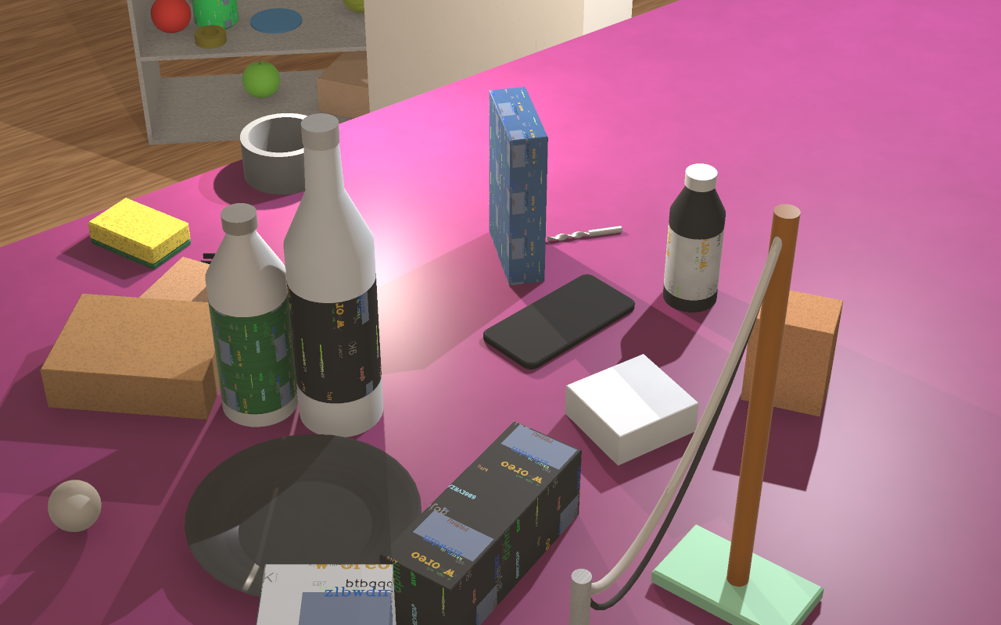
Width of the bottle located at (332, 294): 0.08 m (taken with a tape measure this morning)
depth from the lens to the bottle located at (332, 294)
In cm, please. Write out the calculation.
True span: about 8.0 cm (from the question)
Edge pixels: (286, 279), (376, 271)
Span in pixels = sqrt((376 - 286)^2 + (279 - 271)^2) = 90 px
Focal length: about 1580 px
Depth = focal length * true span / span in pixels = 1580 * 8.0 / 90 = 140.4 cm
